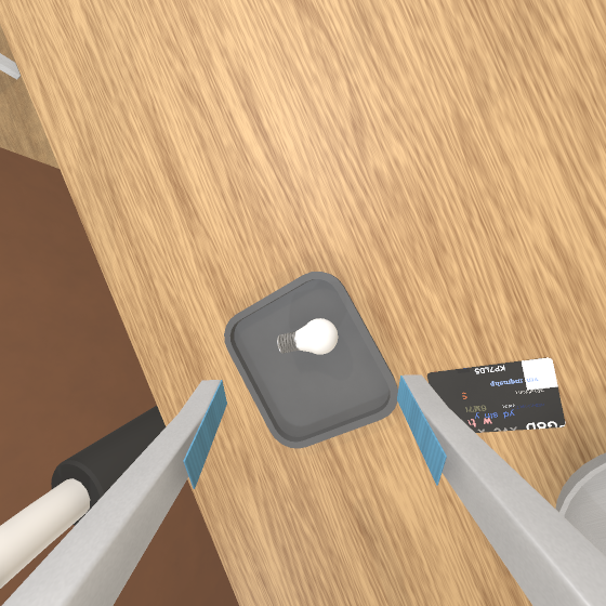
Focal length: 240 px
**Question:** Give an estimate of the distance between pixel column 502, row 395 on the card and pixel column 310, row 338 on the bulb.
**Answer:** about 157 millimetres

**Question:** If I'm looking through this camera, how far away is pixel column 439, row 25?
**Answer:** about 175 millimetres

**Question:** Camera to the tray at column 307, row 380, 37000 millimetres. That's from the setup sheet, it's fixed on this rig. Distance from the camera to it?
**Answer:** It looks closer to 223 millimetres, so I'd double-check that 37000 millimetres.

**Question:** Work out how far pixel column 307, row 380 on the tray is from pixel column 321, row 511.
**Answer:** about 134 millimetres

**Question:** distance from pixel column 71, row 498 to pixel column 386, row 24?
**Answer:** about 557 millimetres

